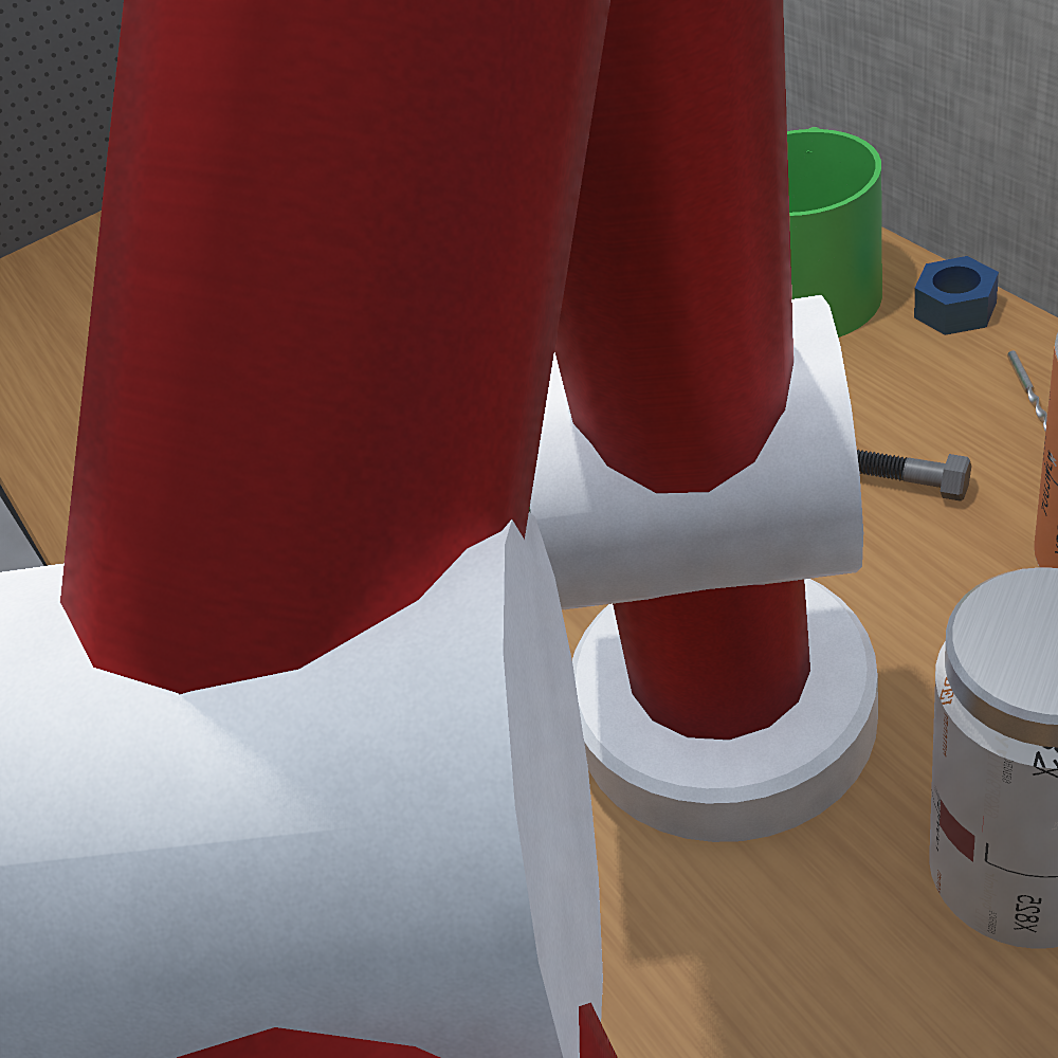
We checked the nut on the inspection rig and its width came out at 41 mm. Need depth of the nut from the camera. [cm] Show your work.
True size = 4.1 cm (given)
Endpoints: (914, 295), (996, 295)
Size in pixels = 996 - 914 = 82 px
Focal length ≈ 1370 px
Distance from the camera = focal length × true size / size in pixels = 1370 × 4.1 / 82 = 68.5 cm
